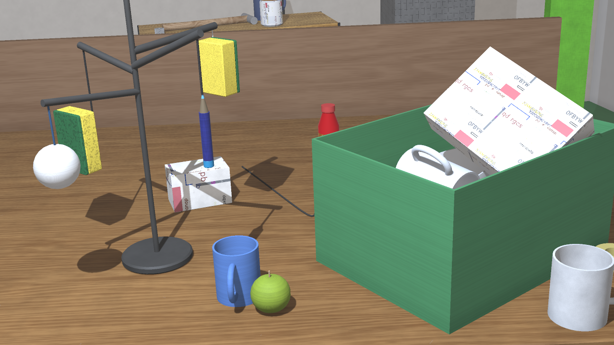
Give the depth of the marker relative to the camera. 113.8 cm.
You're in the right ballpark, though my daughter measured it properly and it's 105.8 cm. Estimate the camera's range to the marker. 105.8 cm.
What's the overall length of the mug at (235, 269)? 10.4 cm.
